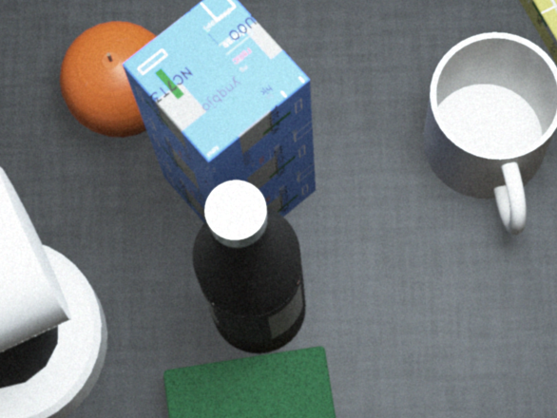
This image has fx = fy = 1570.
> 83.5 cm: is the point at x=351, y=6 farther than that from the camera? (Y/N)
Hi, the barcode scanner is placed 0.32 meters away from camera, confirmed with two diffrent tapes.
Y.
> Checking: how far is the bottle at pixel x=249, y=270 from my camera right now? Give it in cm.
83.1
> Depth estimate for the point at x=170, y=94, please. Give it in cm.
82.3
